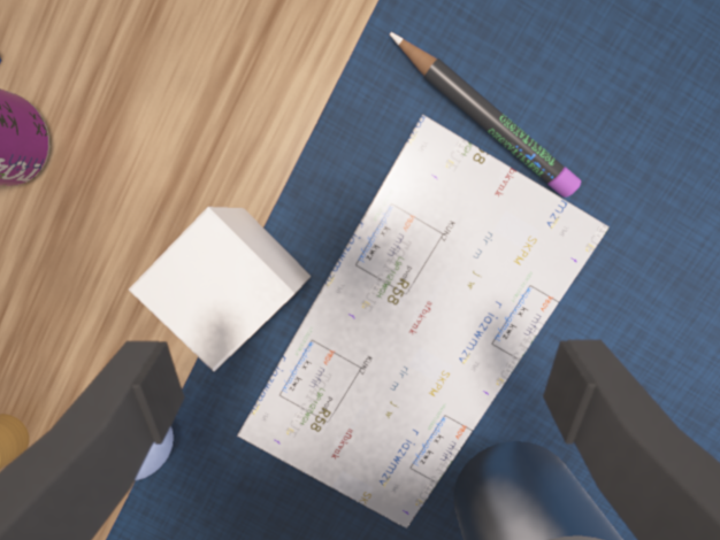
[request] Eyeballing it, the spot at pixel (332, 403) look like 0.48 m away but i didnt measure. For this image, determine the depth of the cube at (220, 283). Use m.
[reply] Approx. 0.191 m.
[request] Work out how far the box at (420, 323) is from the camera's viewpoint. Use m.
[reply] Approx. 0.214 m.
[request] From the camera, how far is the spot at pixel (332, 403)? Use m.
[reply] Approx. 0.222 m.
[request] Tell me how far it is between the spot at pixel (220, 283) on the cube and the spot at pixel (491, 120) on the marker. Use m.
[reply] Approx. 0.164 m.
